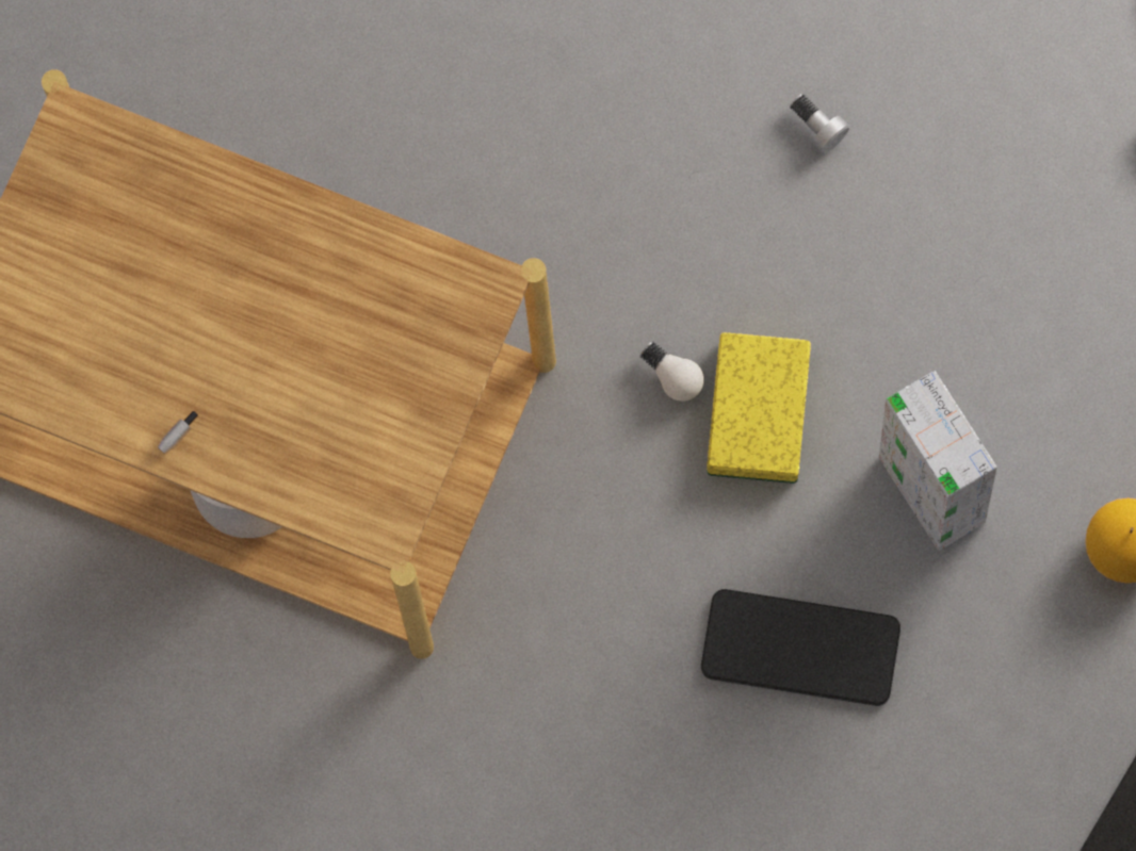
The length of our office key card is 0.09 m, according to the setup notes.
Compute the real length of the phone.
0.14 m.

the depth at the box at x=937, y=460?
4.02 m.

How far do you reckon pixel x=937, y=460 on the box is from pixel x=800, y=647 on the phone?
0.22 m.

